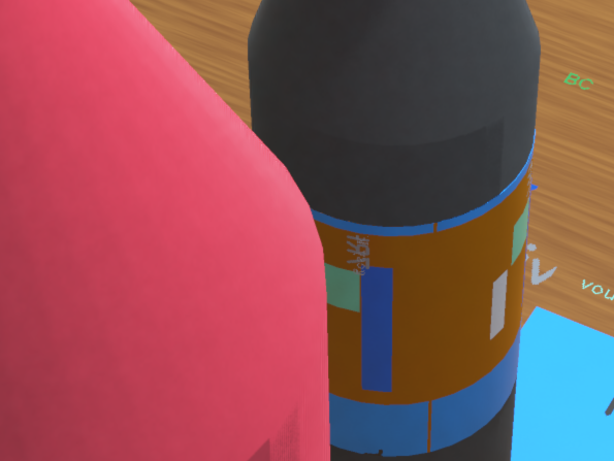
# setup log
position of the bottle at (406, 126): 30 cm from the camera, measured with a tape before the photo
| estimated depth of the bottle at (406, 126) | 30 cm |
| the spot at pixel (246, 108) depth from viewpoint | 45.4 cm |
